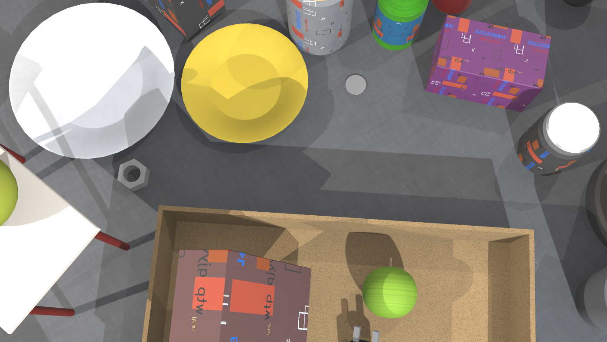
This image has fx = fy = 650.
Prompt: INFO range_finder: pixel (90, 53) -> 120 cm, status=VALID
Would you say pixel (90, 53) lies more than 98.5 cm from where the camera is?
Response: Yes.

